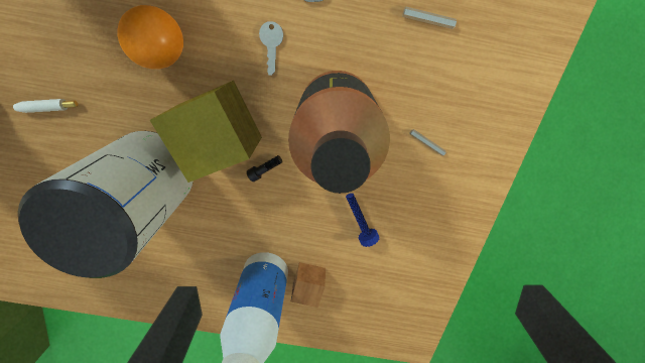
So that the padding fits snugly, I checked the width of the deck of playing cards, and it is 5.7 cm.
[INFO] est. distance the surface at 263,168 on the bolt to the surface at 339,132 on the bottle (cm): 14.2
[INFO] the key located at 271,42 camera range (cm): 26.9
